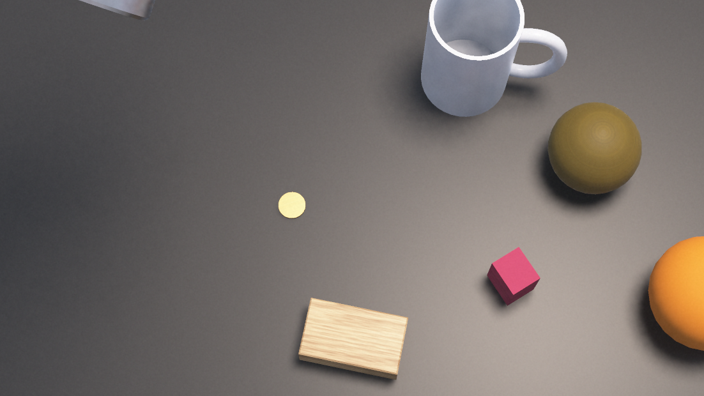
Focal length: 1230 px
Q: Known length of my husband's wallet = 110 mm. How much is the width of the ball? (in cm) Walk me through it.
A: Depth ~ 87.3 cm
Edges: (548, 148), (641, 148)
Size in pixels = 641 - 548 = 93 px
Real size = depth * size in pixels / focal length = 87.3 * 93 / 1230 = 6.6 cm
